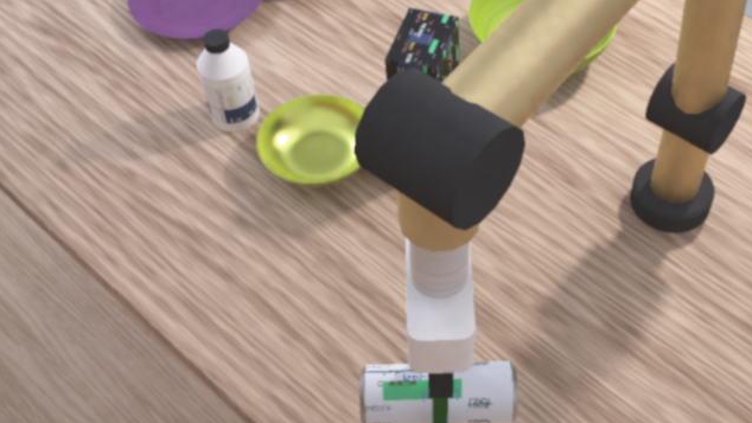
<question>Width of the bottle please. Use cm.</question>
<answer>5.7</answer>
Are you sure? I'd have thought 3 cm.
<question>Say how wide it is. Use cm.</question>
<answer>5.7</answer>
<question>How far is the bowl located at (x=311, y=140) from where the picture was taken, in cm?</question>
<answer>124.2</answer>
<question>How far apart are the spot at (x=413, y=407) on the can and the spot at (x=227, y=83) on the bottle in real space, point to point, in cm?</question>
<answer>54</answer>
